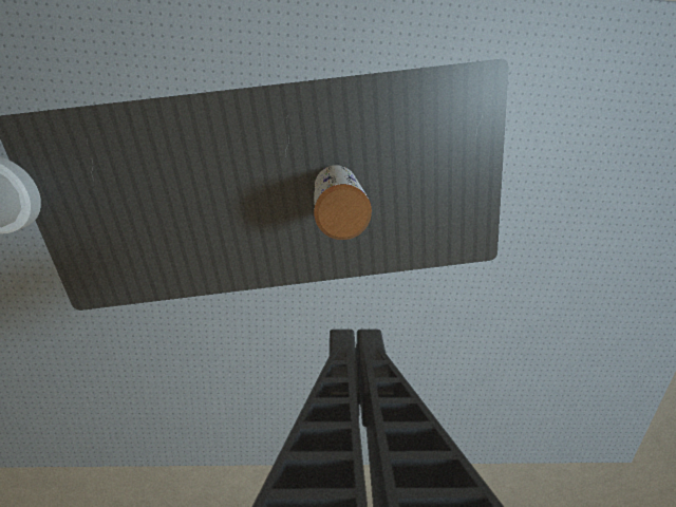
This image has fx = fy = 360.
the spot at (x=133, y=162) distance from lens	16.9 inches
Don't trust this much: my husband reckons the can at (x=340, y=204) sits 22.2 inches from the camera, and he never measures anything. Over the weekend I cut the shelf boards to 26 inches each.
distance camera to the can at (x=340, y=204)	12.8 inches
